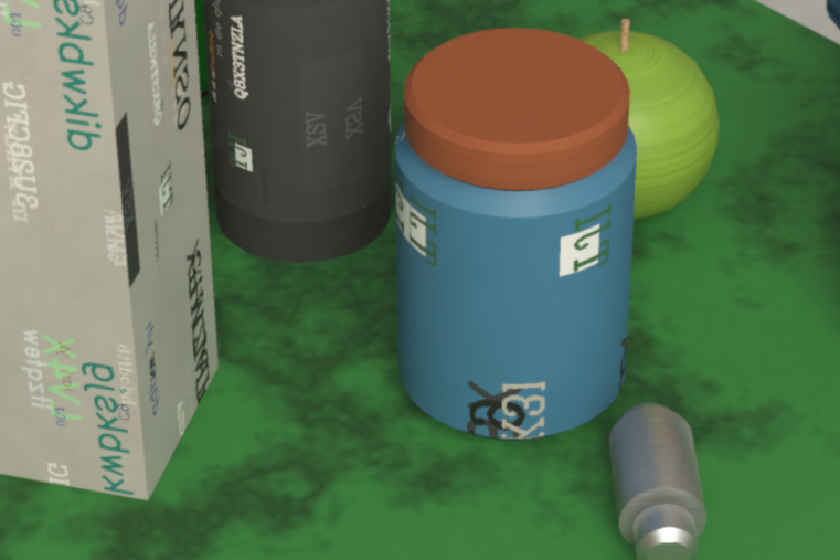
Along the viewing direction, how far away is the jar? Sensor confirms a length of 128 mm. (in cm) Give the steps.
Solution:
Real size = 12.8 cm (as stated)
Edge pixels: (516, 28), (516, 440)
Apparent size = 440 - 28 = 412 px
Focal length ~ 2630 px
Distance from the camera = focal length * real size / apparent size = 2630 * 12.8 / 412 = 81.7 cm
